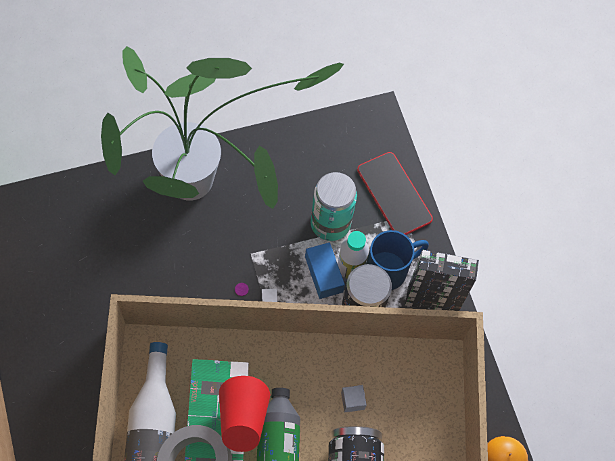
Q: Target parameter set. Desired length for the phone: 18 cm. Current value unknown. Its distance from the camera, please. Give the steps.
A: Real size ~ 15.6 cm
Edge pixels: (374, 159), (416, 230)
Size in the image = sqrt((416 - 374)**2 + (230 - 159)**2) = 82 px
Focal length ~ 1030 px
Depth = focal length * real size / size in the image = 1030 * 15.6 / 82 = 196.0 cm
